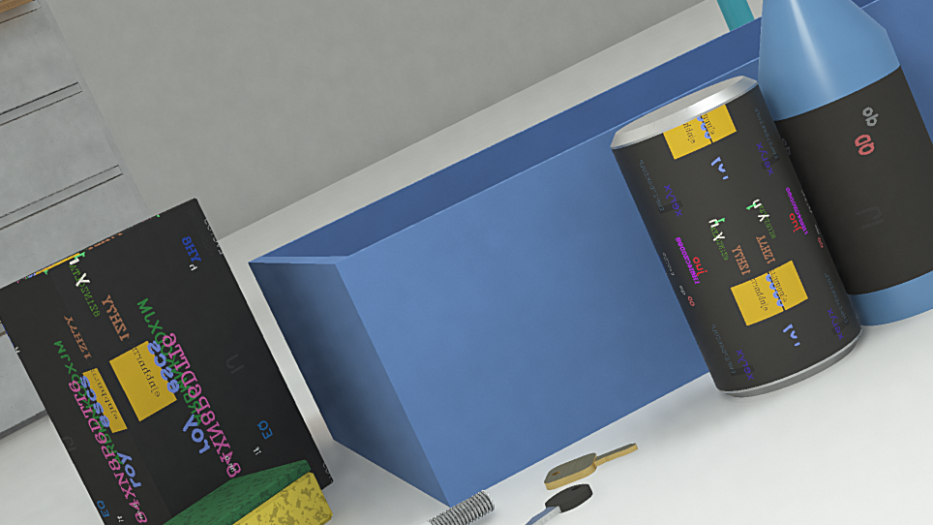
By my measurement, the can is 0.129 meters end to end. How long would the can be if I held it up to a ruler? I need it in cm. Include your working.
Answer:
True span = 12.9 cm (from the question)
Answer: 12.9 cm
